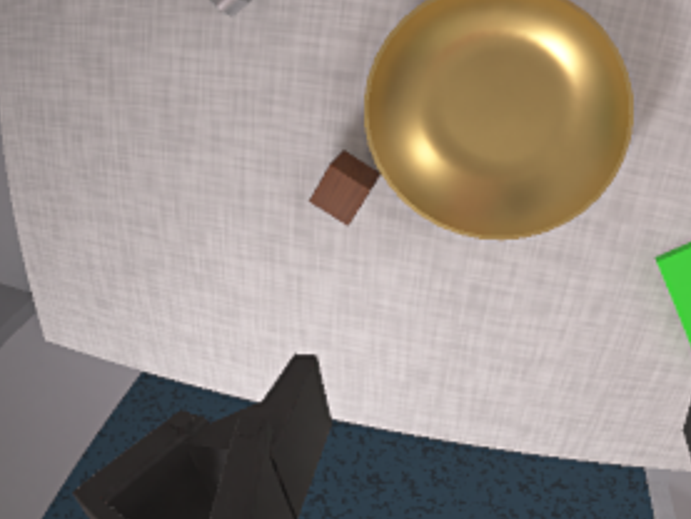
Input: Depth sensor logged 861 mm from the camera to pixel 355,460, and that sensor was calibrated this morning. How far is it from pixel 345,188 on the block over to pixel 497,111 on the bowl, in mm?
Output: 132
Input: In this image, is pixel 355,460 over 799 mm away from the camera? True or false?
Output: True.
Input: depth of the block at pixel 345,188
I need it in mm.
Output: 445
